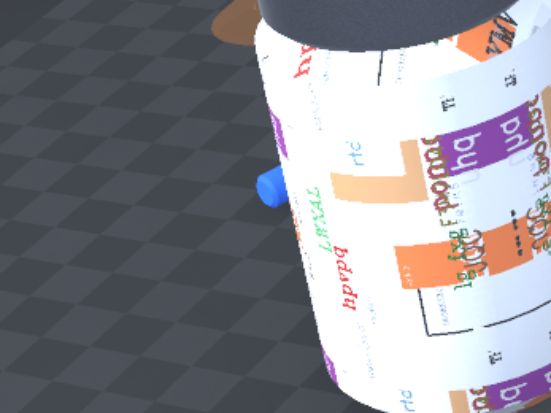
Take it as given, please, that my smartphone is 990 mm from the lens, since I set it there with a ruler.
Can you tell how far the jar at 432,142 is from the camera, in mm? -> 509 mm.
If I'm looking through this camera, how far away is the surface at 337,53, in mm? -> 509 mm.
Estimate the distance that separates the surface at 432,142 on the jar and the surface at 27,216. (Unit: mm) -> 181 mm.
